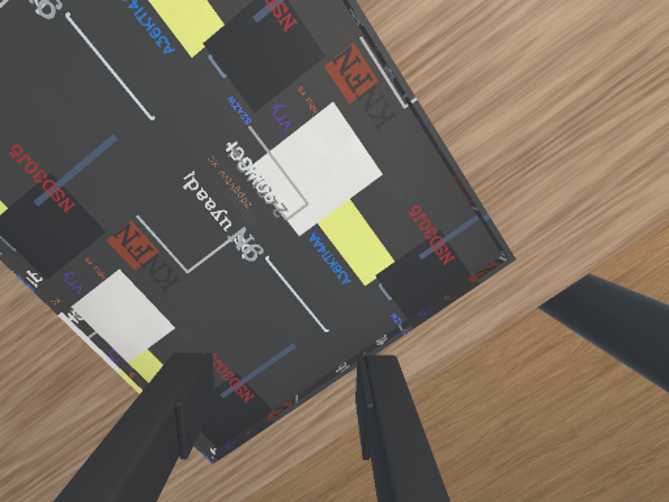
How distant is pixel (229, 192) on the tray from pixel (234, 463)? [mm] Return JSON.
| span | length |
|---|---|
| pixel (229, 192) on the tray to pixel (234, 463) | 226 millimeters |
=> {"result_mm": 226}
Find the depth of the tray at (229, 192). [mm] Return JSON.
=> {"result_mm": 235}
